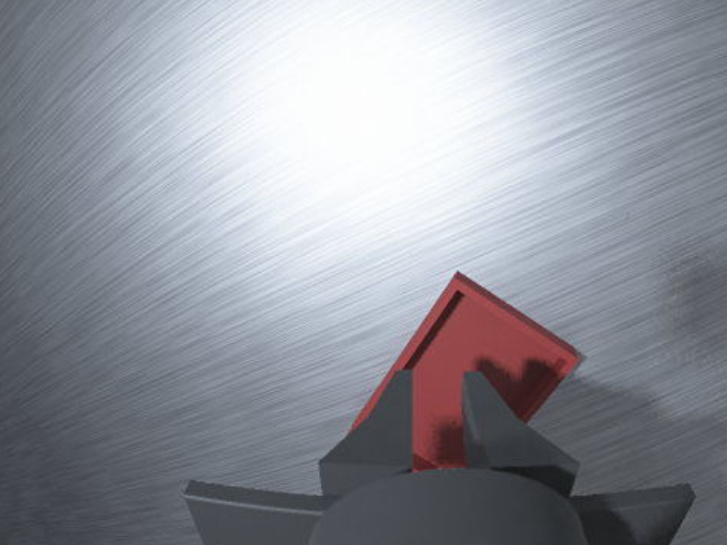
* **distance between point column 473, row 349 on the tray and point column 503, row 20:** 15 cm.
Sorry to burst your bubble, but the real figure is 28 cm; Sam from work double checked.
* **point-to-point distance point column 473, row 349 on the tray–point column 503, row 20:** 28 cm.
